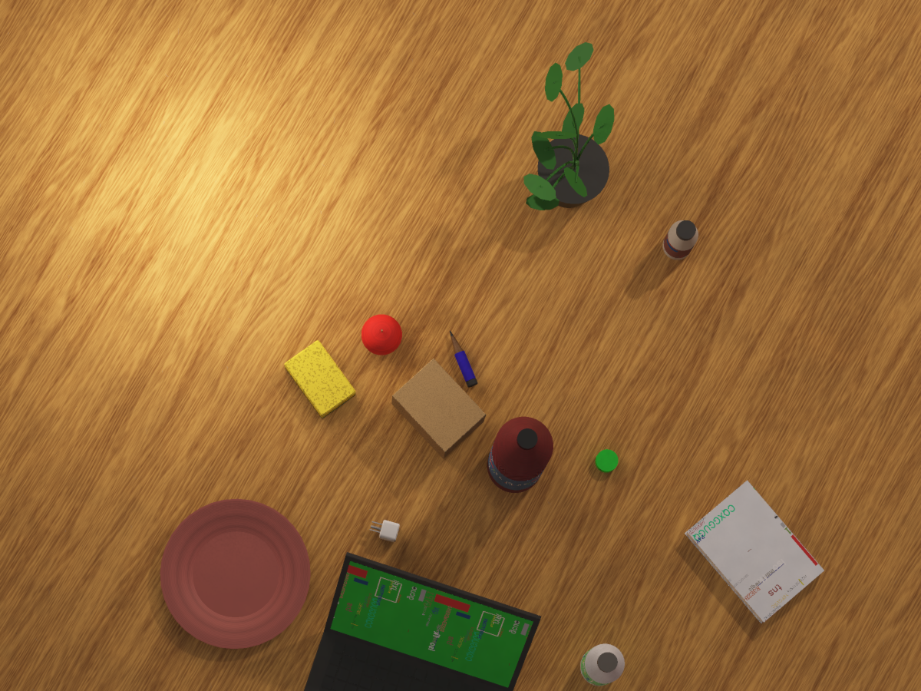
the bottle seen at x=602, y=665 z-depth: 3.9 meters
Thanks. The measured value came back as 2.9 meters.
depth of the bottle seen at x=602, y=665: 2.9 meters
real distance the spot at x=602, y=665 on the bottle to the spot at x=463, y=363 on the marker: 0.4 meters
